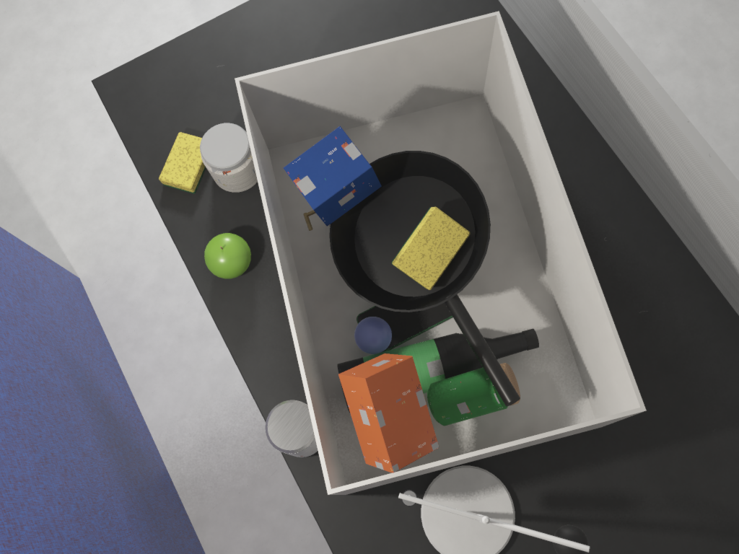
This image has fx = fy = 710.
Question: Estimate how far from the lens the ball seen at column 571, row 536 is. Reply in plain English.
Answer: Estimated at 81.7 centimeters.

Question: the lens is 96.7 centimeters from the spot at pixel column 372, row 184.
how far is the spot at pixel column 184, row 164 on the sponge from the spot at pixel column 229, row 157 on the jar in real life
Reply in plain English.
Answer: It comes to 11.3 centimeters.

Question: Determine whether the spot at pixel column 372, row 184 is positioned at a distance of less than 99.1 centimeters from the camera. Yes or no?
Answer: yes

